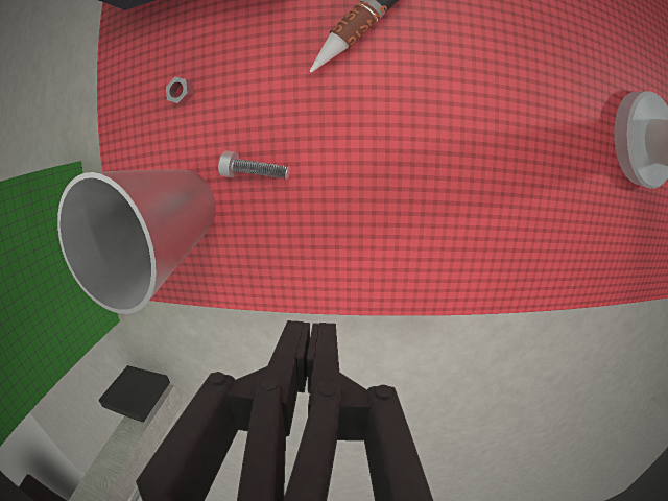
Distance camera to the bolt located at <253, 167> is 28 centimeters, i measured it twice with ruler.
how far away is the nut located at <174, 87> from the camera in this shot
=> 26.6 centimeters.
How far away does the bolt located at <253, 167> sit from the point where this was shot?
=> 28 centimeters.
